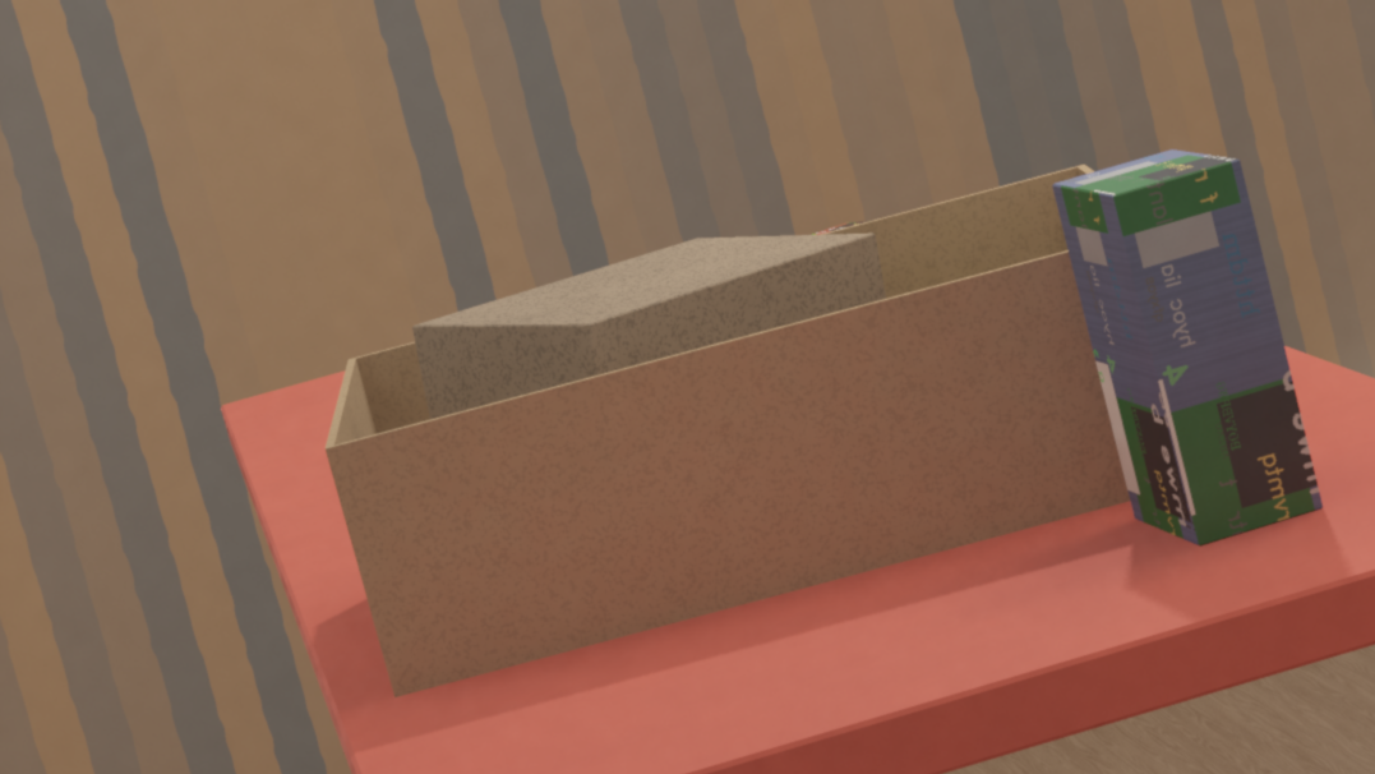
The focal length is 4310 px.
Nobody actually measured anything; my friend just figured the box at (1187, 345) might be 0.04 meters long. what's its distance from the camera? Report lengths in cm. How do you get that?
True span ≈ 17.2 cm
Edges: (1142, 158), (1235, 534)
Span in pixels = √((1235 − 1142)² + (534 − 158)²) = 387 px
Depth = focal length × true span / span in pixels = 4310 × 17.2 / 387 = 191.6 cm
